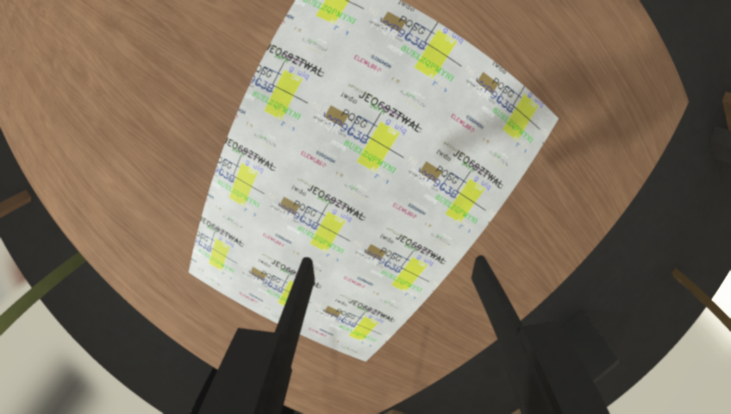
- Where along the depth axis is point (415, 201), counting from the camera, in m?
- About 0.205 m.
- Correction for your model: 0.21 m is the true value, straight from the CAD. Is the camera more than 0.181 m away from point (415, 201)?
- Yes.
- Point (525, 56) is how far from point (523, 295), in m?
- About 0.218 m.
